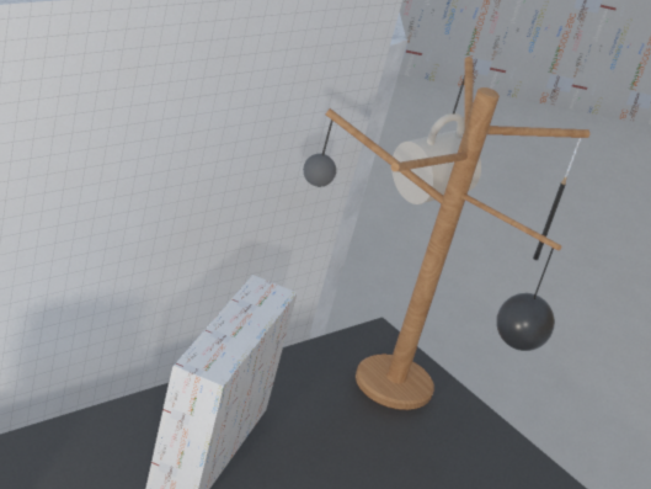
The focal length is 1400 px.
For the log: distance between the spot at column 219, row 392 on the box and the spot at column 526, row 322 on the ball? 0.36 metres
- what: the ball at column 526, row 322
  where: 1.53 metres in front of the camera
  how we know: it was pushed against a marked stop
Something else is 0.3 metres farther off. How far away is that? 1.83 metres
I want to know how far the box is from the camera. 1.38 metres
